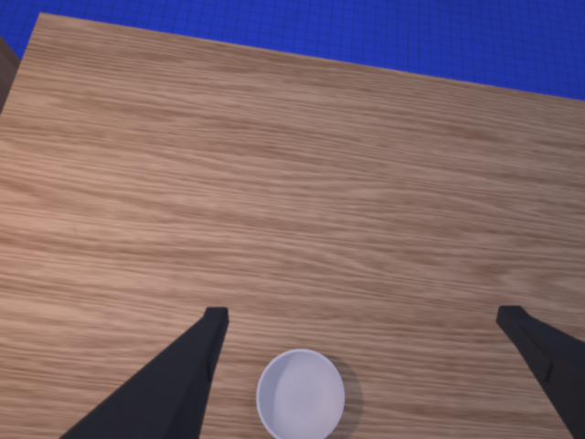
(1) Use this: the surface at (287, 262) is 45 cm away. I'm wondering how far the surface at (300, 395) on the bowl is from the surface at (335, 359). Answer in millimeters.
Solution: approximately 53 mm
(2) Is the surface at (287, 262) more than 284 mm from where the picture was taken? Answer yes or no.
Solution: yes
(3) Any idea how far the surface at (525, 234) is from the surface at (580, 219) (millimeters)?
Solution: approximately 89 mm
